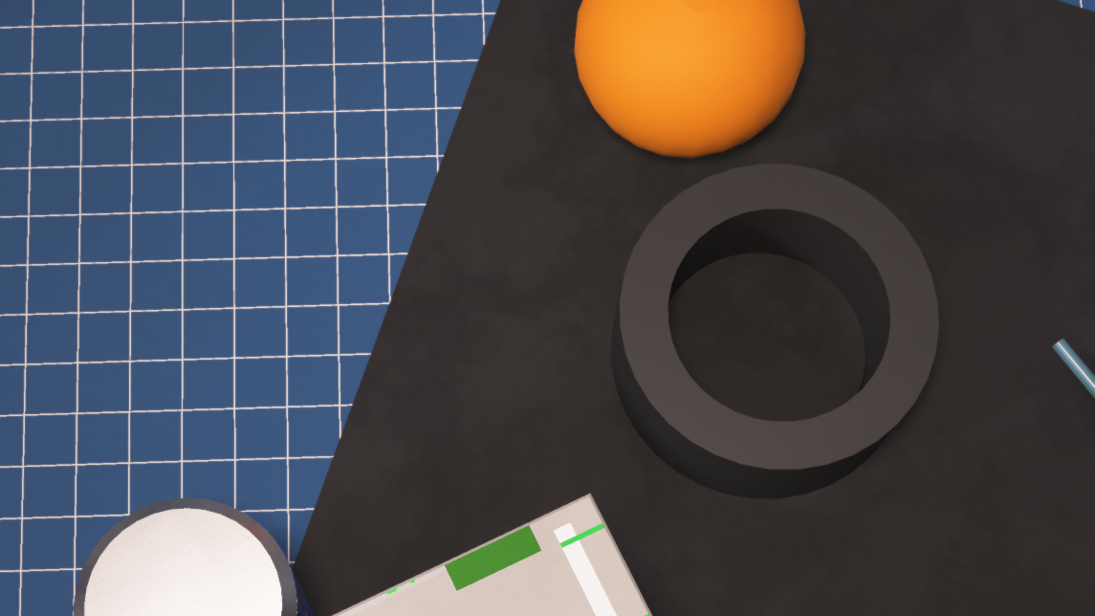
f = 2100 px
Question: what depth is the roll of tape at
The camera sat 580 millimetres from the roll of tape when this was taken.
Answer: 580 millimetres.

